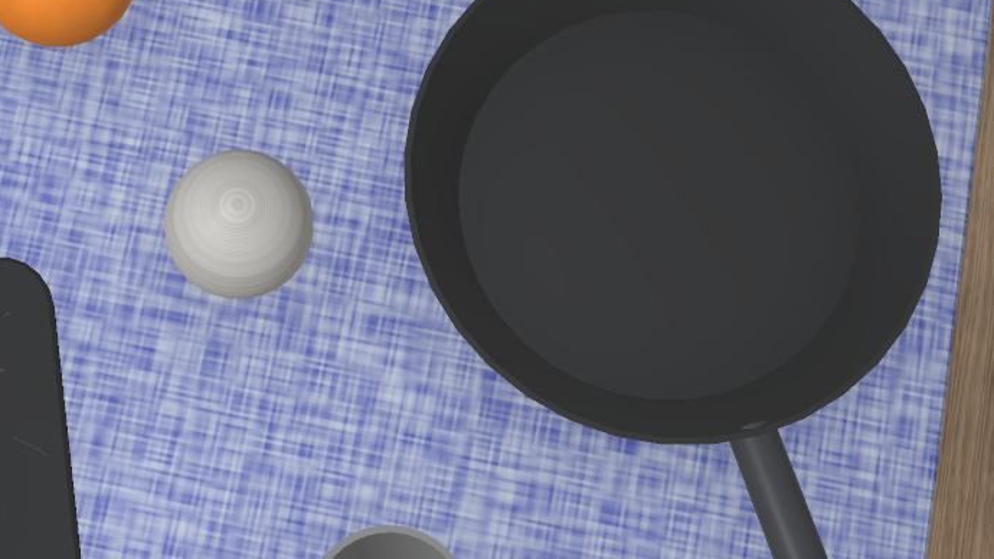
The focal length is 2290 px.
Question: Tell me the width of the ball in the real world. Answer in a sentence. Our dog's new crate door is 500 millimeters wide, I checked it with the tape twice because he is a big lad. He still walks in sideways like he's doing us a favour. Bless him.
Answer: That'd be about 65 millimeters.

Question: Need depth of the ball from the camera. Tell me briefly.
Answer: 989 millimeters from the camera.

